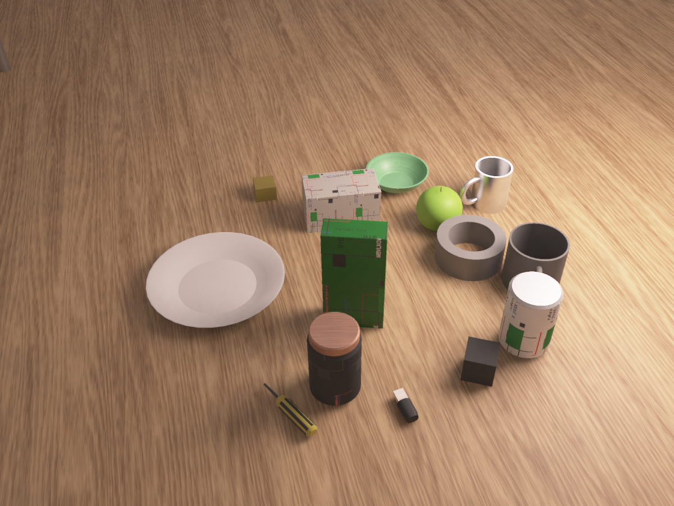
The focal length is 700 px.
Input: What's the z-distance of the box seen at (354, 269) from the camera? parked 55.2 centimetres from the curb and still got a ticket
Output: The camera is 98.9 centimetres from the box seen at (354, 269).
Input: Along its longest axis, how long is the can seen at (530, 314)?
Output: Estimated 12.5 centimetres.
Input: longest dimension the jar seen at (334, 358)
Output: 13 centimetres or so.
